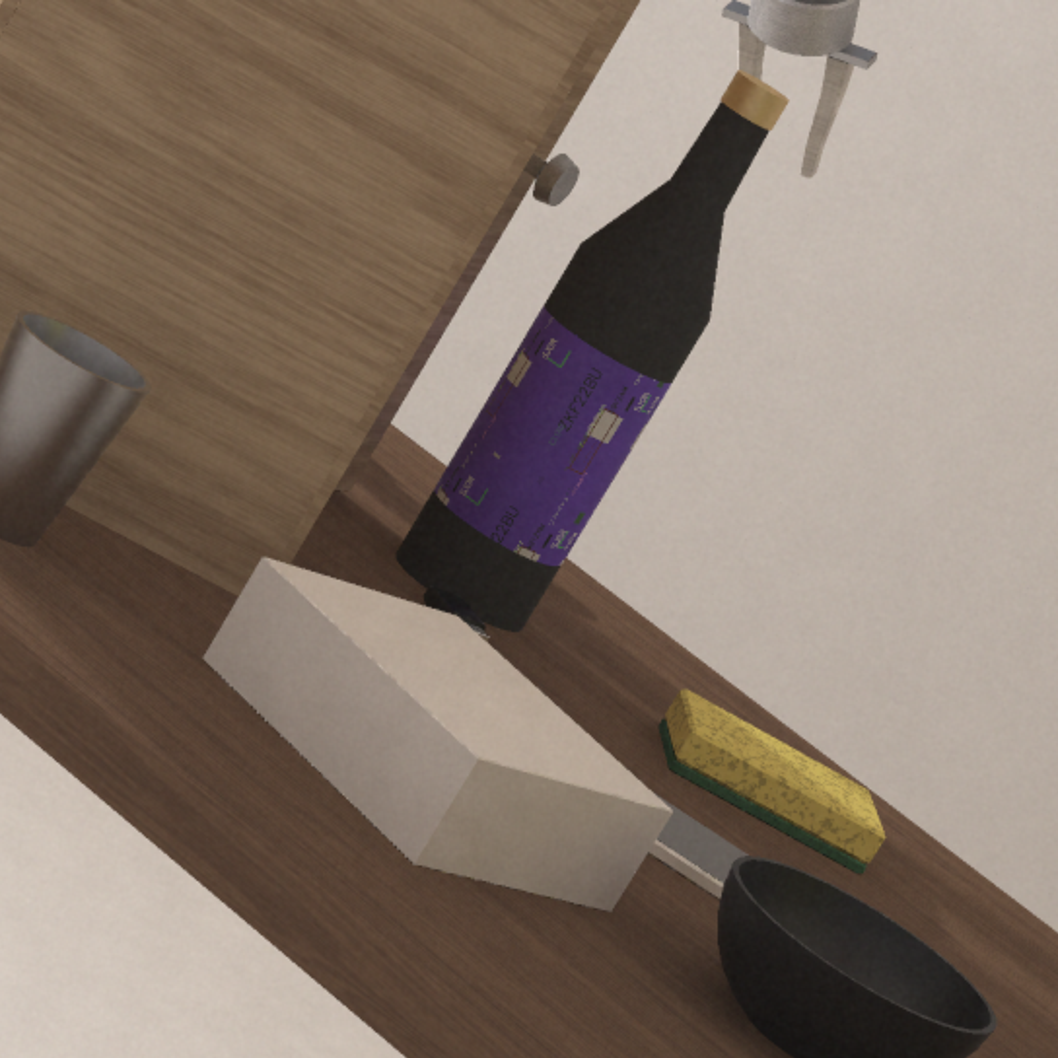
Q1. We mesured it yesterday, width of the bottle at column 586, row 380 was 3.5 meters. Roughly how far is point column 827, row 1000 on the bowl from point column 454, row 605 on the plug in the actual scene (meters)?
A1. 0.46 meters.

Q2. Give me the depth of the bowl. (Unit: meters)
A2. 1.97 meters.

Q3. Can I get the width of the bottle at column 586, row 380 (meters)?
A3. It looks closer to 0.07 meters, so I'd double-check that 3.5 meters.

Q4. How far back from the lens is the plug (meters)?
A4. 2.36 meters.

